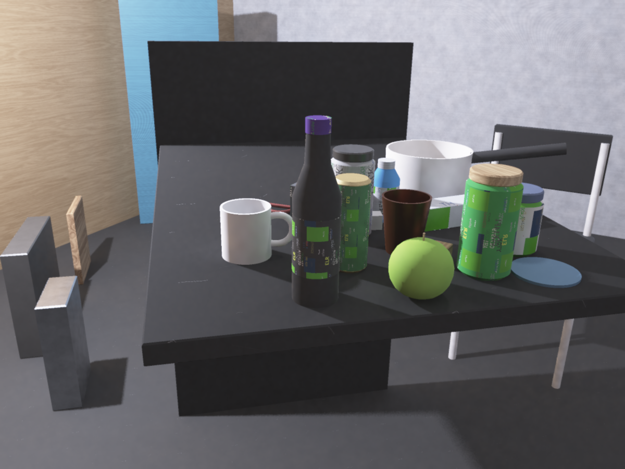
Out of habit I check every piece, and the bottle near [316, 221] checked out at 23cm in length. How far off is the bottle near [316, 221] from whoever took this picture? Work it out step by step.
Real span = 23.0 cm, as given
Edges: (316, 115), (316, 307)
Span in the image = 307 − 115 = 192 px
Focal length ≈ 570 px
Distance from the camera = focal length × real span / span in the image = 570 × 23.0 / 192 = 68.3 cm
